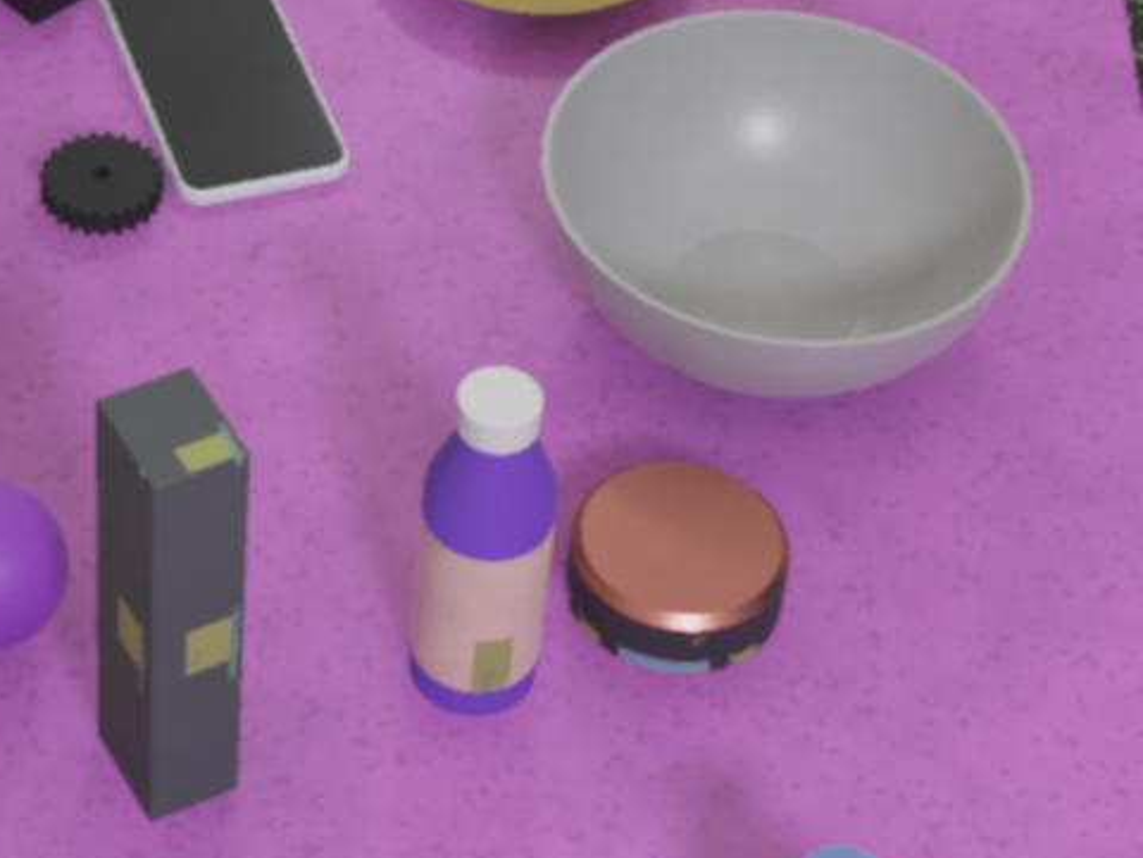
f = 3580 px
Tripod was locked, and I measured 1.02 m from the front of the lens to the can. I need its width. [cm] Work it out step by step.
Distance ≈ 102.0 cm (as stated)
Endpoints: (565, 568), (789, 568)
Span in the image = 789 - 565 = 224 px
True span = distance × span in the image / focal length = 102.0 × 224 / 3580 = 6.4 cm
